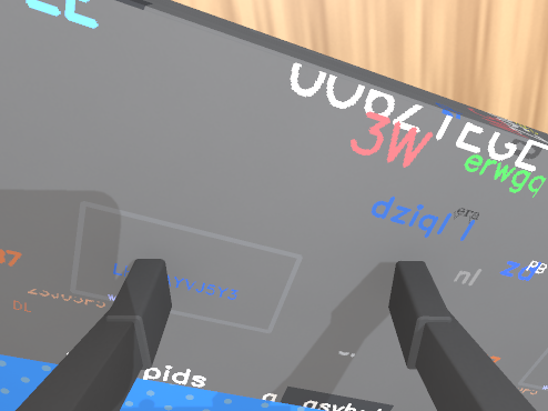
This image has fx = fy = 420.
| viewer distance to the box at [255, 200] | 11 cm |
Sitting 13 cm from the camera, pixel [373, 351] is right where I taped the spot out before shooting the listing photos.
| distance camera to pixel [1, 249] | 11 cm |
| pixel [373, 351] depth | 13 cm |
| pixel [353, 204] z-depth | 11 cm |
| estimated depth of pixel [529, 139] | 10 cm |
